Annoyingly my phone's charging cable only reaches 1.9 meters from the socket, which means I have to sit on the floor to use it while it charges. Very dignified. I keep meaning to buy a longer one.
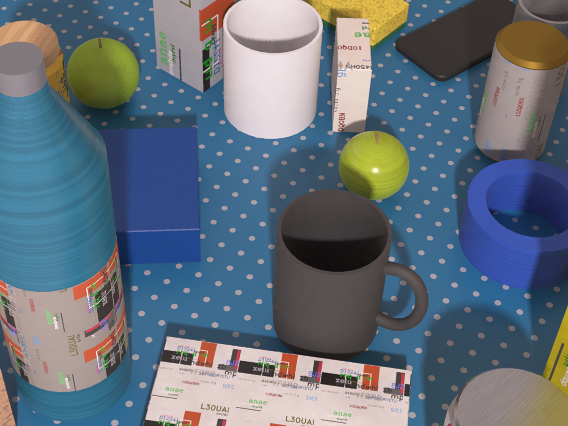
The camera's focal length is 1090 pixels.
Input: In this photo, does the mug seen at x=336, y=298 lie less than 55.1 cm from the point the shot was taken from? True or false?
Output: false
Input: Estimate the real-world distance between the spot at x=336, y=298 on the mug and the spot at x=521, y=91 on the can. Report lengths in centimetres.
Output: 28
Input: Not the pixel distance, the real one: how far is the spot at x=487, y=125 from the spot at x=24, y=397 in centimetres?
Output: 47.3
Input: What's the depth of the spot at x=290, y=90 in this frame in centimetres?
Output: 99.2
